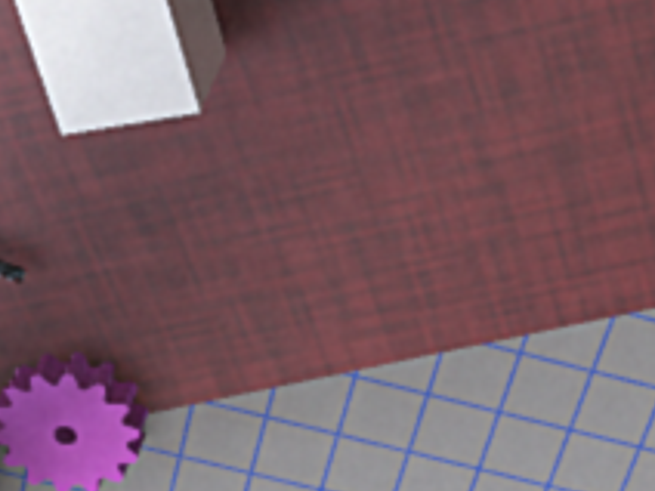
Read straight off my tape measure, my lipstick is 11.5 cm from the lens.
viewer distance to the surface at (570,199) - 50.1 cm
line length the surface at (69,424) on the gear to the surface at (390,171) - 14.7 cm
